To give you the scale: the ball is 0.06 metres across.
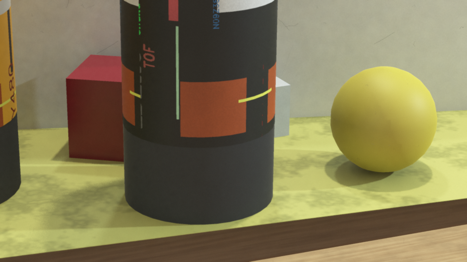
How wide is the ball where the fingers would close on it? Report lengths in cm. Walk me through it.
Real size = 6.0 cm (given)
So the width is 6.0 cm.
